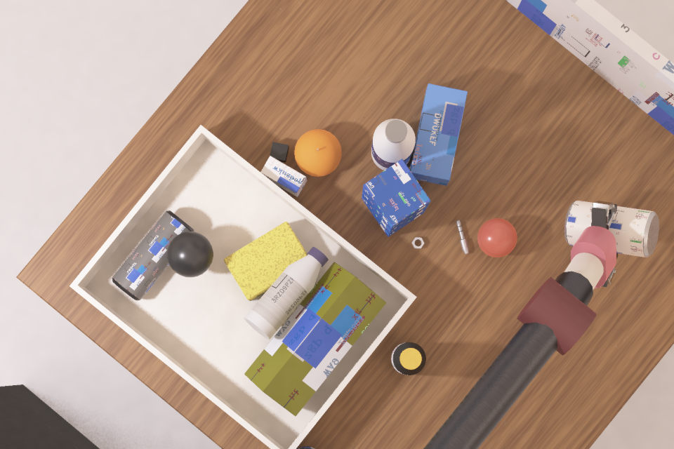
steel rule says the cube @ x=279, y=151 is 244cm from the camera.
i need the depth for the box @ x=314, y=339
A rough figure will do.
Depth: 235cm.
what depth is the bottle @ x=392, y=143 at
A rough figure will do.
It's 226cm away.
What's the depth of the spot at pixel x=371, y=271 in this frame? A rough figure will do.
The camera is 245cm from the spot at pixel x=371, y=271.
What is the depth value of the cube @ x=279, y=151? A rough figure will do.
The stated value is 244cm.
